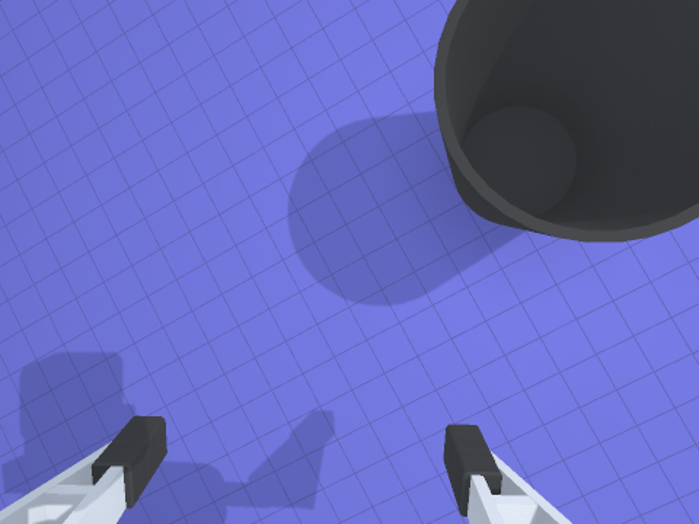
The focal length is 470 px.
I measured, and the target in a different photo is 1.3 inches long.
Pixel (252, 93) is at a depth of 9.4 inches.
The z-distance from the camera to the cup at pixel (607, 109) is 7.1 inches.
